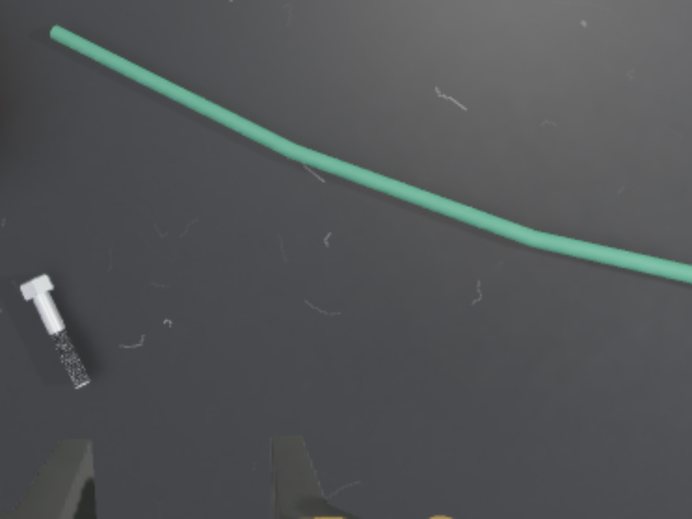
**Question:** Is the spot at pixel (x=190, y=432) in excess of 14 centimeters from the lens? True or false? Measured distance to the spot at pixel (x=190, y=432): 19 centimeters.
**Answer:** true

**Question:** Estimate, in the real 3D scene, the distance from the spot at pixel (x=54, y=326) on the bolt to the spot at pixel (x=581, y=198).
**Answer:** The Euclidean distance from the spot at pixel (x=54, y=326) on the bolt to the spot at pixel (x=581, y=198) measures 12.6 centimeters.

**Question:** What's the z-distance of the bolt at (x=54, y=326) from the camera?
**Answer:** The depth of the bolt at (x=54, y=326) is 18.7 centimeters.

